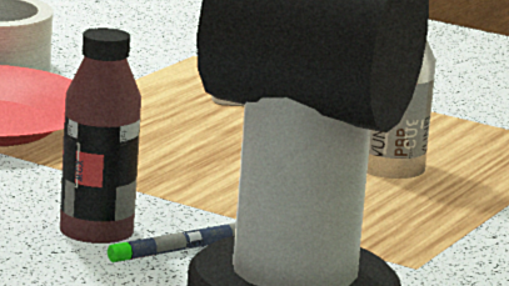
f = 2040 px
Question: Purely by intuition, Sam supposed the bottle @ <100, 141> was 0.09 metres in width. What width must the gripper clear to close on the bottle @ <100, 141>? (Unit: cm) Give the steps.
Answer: Distance from the camera ≈ 128.3 cm
Edge pixels: (64, 133), (139, 137)
Span in pixels = √((139 - 64)² + (137 - 133)²) = 75 px
True span = distance from the camera × span in pixels / focal length = 128.3 × 75 / 2040 = 4.7 cm
